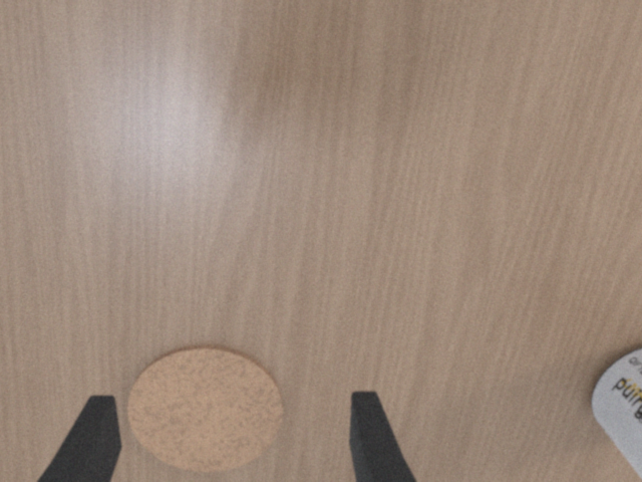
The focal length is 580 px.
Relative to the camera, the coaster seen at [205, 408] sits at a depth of 333mm.
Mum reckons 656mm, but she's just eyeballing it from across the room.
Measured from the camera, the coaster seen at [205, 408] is 333mm away.
